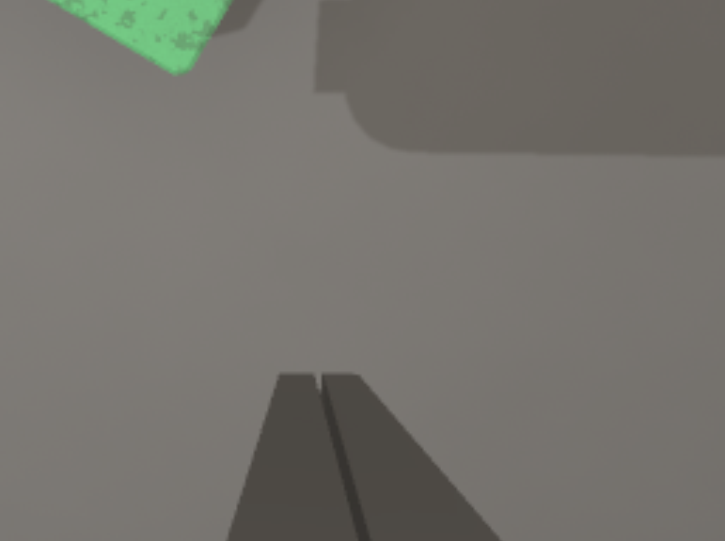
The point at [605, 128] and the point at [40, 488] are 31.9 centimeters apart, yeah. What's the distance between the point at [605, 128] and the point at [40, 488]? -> 31.9 centimeters
